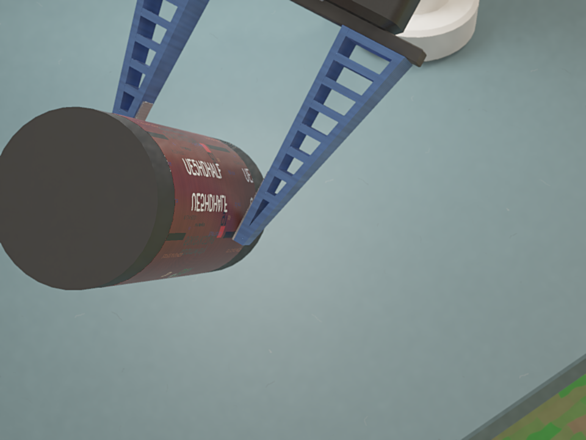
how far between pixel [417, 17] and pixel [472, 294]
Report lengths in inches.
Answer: 10.6
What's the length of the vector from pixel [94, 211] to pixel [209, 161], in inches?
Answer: 2.6
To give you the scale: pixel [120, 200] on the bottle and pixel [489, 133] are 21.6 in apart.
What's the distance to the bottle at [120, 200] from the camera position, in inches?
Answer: 13.2
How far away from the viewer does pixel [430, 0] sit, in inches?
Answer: 34.3
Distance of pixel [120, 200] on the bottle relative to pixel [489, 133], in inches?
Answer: 21.6
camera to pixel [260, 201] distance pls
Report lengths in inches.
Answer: 16.2
